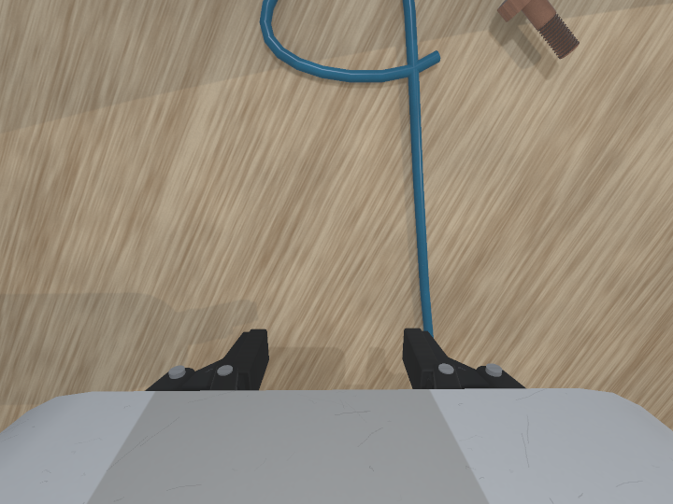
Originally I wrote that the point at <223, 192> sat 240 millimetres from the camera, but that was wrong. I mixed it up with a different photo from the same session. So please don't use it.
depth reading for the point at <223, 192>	178 millimetres
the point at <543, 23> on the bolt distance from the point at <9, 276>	329 millimetres
